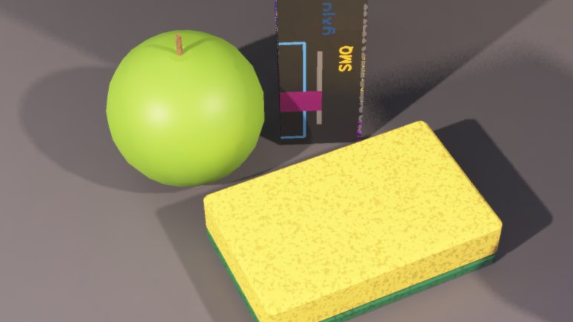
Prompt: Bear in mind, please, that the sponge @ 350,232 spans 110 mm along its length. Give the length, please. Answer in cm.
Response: 11 cm.

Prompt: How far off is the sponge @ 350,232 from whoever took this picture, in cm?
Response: 50.6 cm.

